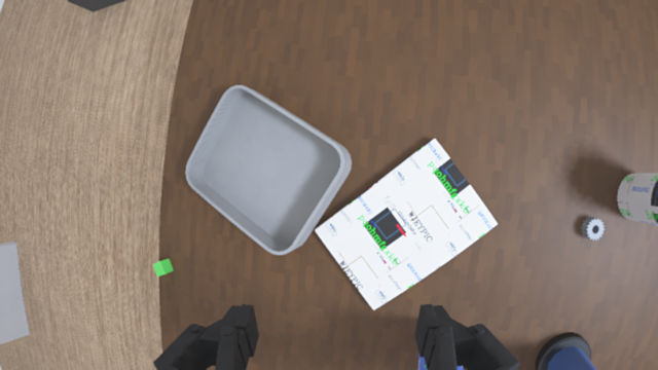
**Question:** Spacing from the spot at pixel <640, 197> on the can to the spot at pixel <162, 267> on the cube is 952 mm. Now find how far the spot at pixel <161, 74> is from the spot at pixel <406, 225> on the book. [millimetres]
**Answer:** 1775

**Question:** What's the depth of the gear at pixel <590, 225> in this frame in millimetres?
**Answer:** 453

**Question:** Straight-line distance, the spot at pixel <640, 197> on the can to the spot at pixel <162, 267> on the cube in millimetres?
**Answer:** 952

